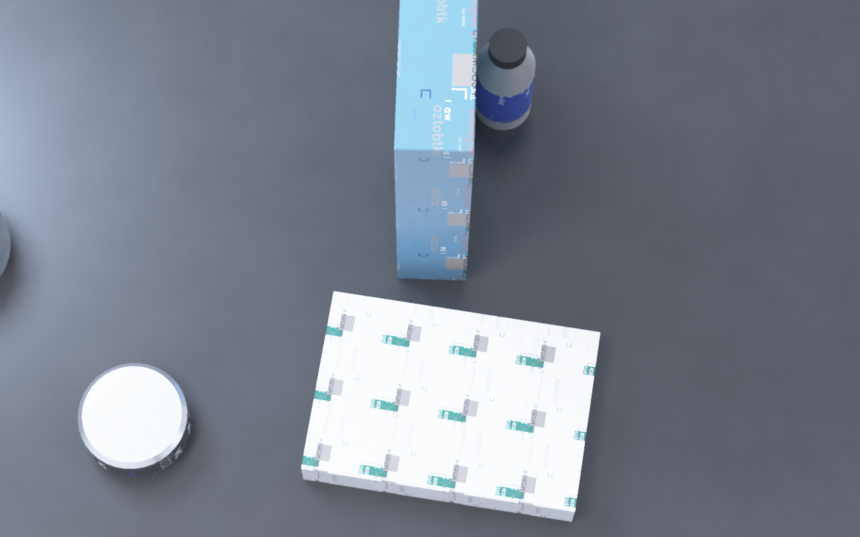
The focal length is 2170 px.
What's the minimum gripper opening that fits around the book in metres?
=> Around 0.15 metres
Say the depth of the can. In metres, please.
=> Around 1.68 metres
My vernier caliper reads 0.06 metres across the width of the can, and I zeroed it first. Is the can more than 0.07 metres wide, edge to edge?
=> No
